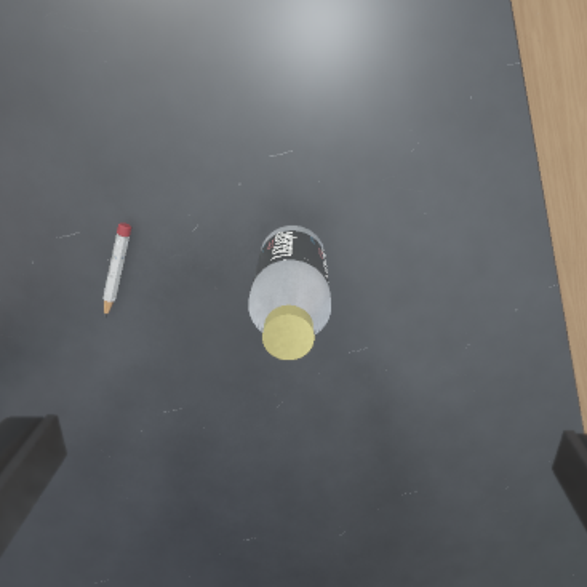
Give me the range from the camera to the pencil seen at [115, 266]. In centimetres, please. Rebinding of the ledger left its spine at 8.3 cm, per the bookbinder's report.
41 cm

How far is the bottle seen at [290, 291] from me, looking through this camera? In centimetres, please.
30 cm

